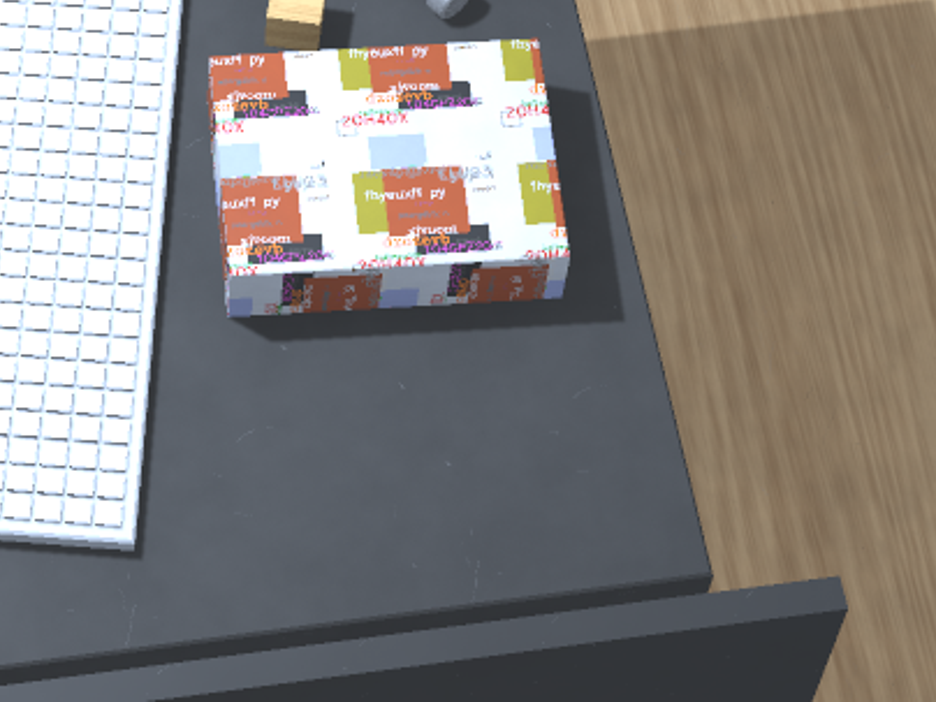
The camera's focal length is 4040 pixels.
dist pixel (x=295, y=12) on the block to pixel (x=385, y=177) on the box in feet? 0.5
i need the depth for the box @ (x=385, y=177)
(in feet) 8.6
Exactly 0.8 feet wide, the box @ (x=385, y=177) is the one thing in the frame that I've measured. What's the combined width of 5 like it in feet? 4
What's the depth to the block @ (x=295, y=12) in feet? 9.7
